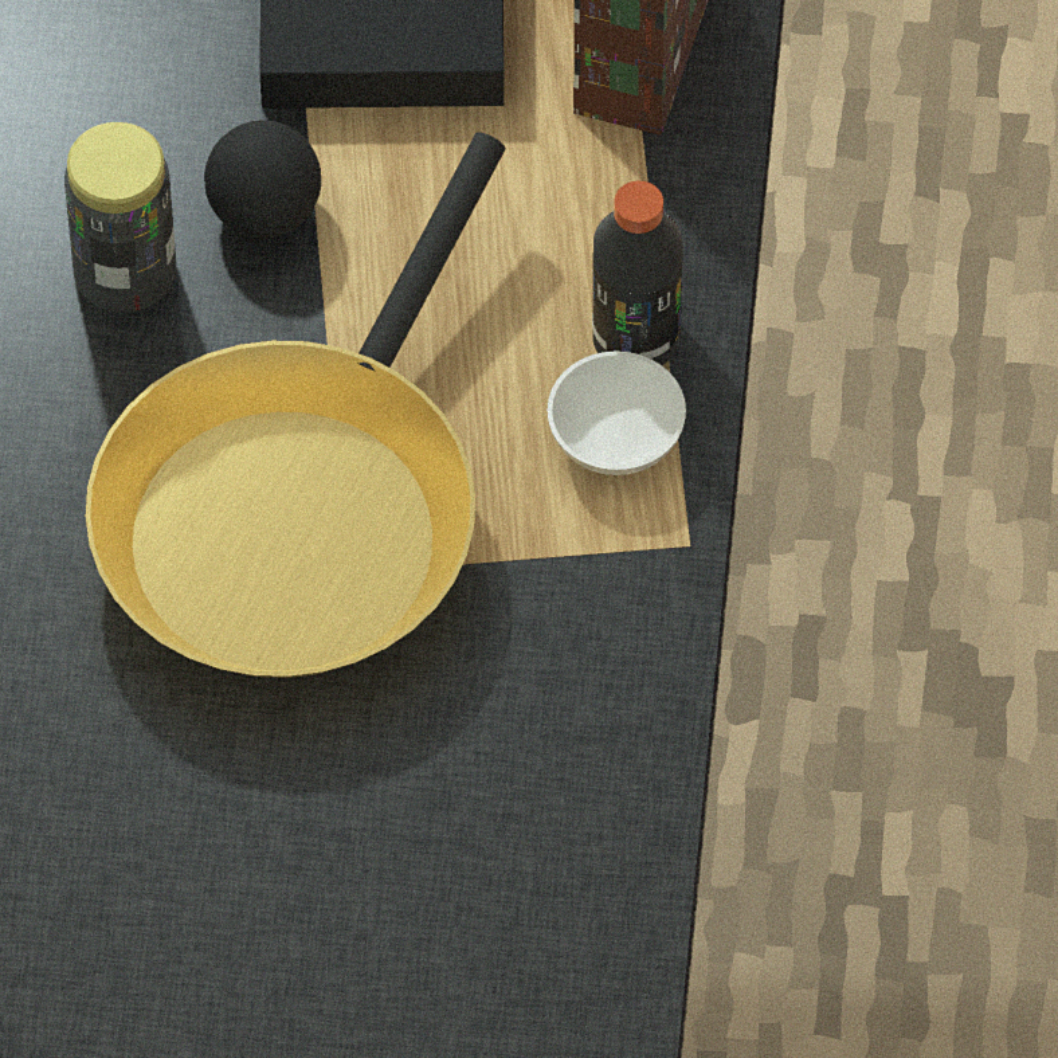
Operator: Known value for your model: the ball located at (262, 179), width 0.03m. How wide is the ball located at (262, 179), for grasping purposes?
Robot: 0.03m
